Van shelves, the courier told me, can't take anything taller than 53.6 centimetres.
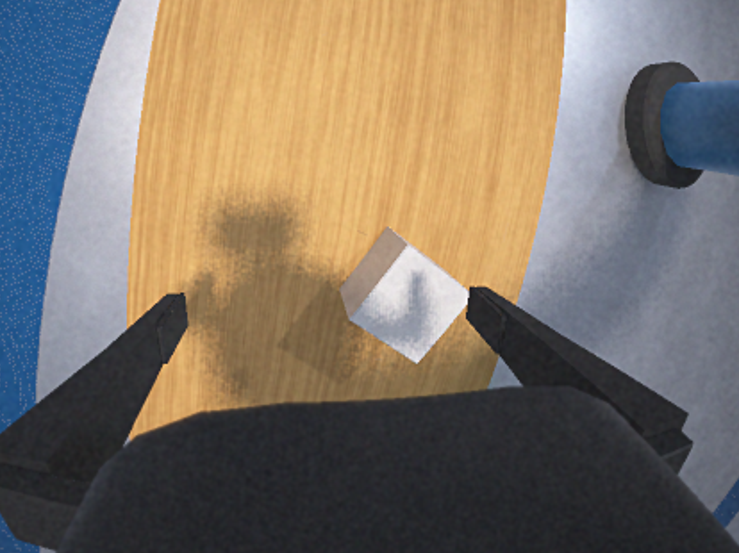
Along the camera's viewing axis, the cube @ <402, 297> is 20.4 centimetres out.
